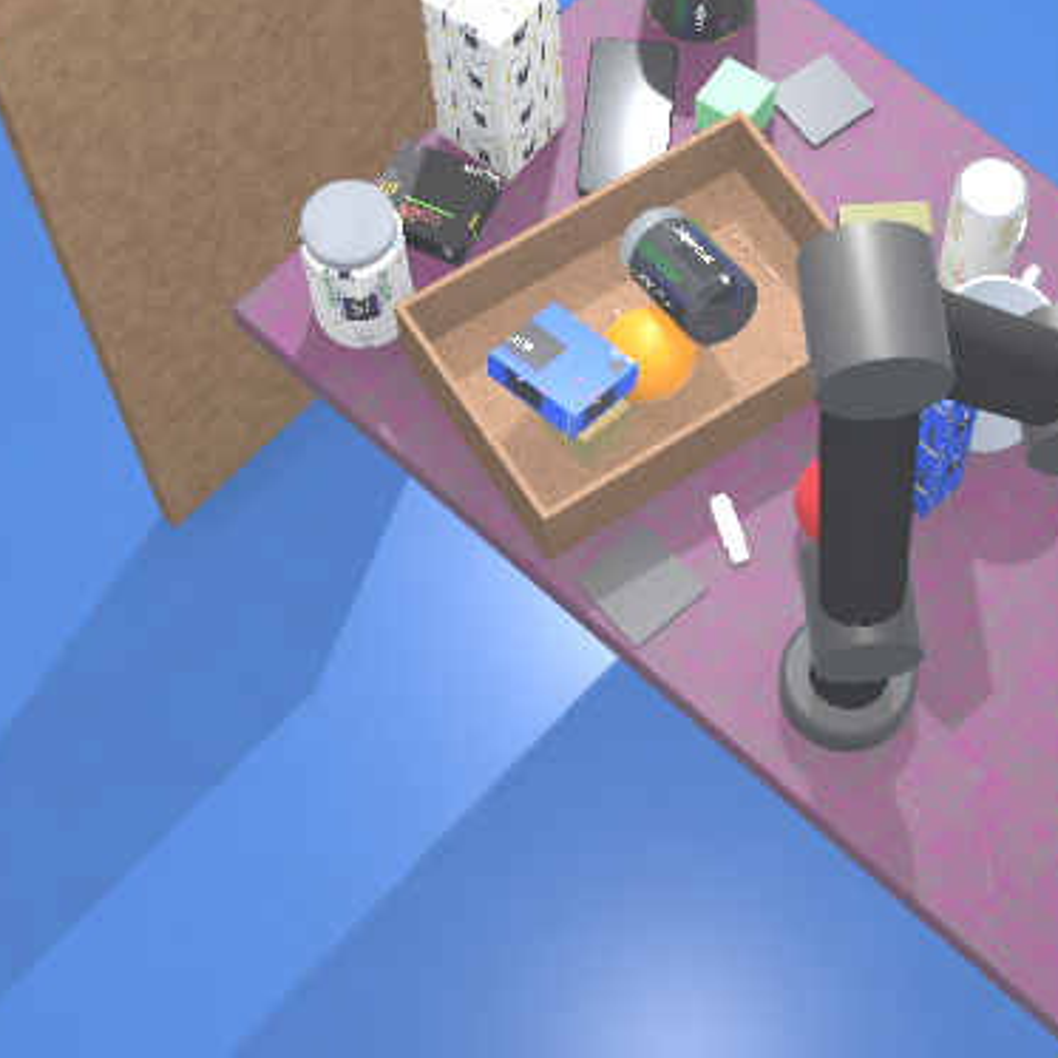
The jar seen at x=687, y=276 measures 0.06 meters across.
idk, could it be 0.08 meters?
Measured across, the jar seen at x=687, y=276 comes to 0.06 meters.
